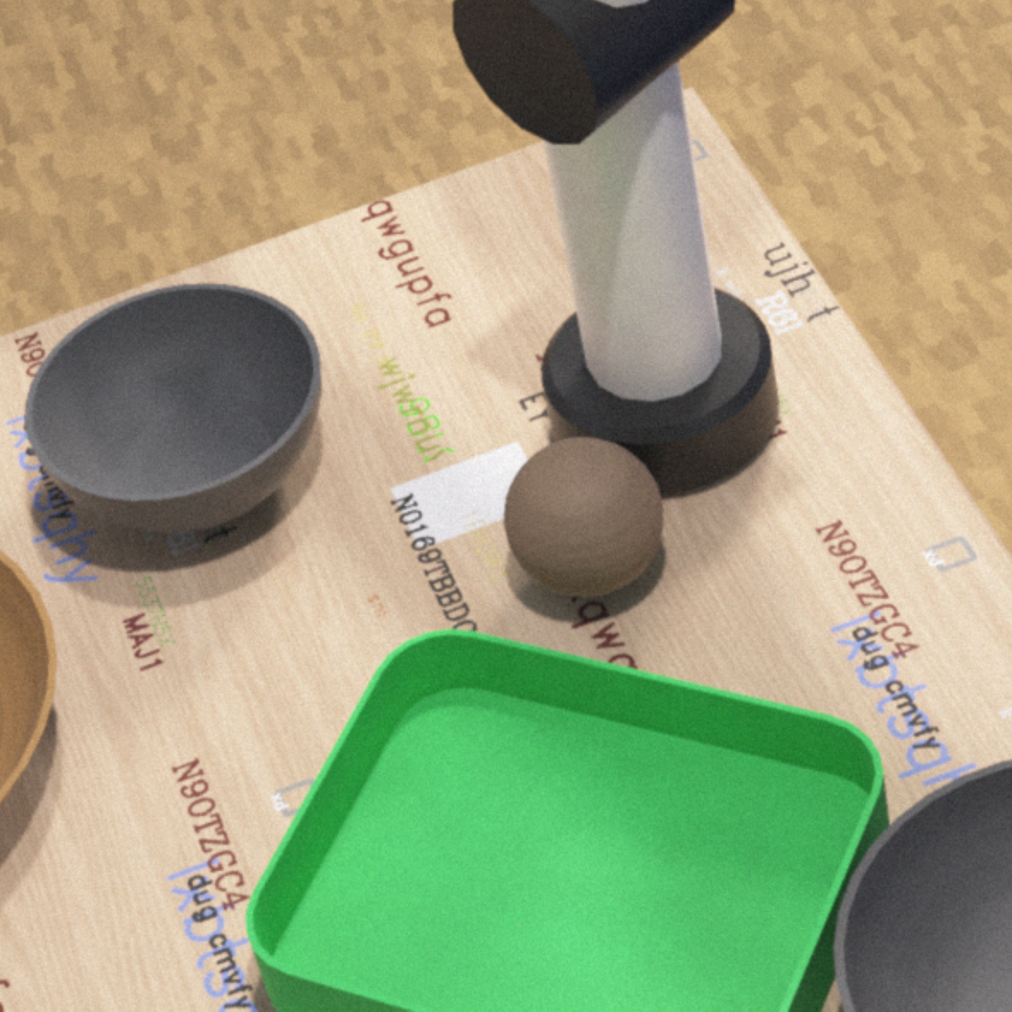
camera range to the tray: 43.1 inches
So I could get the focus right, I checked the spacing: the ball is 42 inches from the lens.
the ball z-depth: 42 inches
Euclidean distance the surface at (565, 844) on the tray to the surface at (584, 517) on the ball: 4.3 inches
